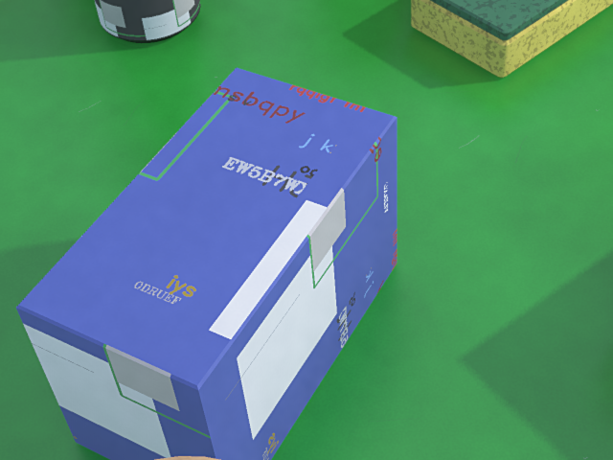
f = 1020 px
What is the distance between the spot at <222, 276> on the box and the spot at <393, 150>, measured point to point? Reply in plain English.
Somewhere around 8.8cm.

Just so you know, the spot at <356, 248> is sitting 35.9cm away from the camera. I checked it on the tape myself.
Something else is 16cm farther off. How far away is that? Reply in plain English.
It works out to 51.9cm.

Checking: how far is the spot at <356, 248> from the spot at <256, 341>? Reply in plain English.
6.8cm

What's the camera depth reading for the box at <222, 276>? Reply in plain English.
Depth: 30.7cm.

